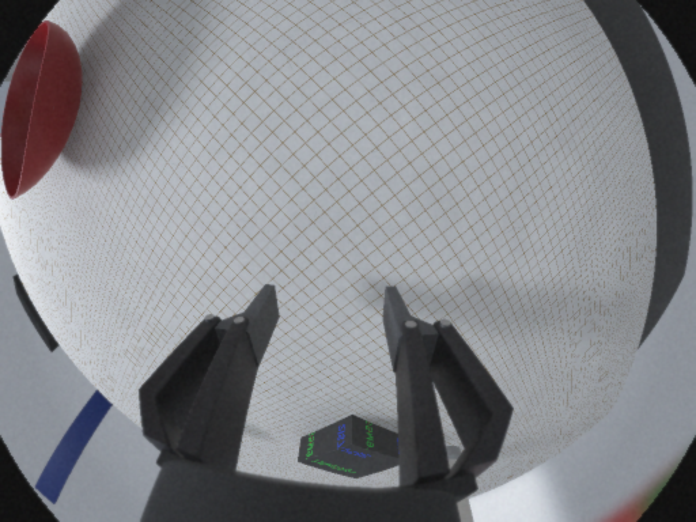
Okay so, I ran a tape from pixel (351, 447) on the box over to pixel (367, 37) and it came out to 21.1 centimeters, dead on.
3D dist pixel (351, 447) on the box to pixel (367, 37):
21.1 centimeters
